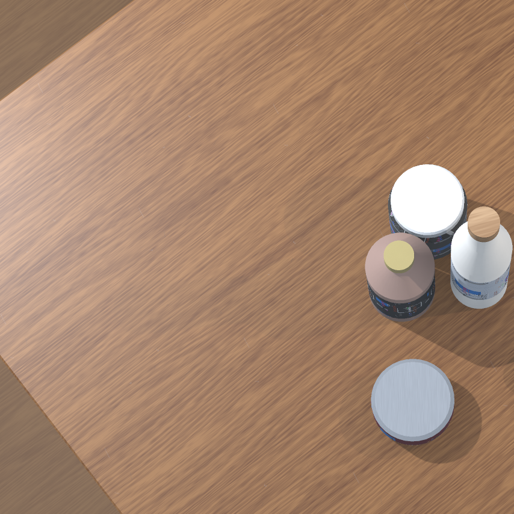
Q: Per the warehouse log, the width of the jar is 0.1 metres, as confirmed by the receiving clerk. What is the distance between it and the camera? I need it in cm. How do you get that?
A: Actual size ~ 10.0 cm (from the question)
Edge pixels: (393, 186), (459, 226)
Size in the image = sqrt((459 - 393)**2 + (226 - 186)**2) = 77 px
Focal length ~ 1790 px
Distance = focal length * actual size / size in the image = 1790 * 10.0 / 77 = 232.5 cm
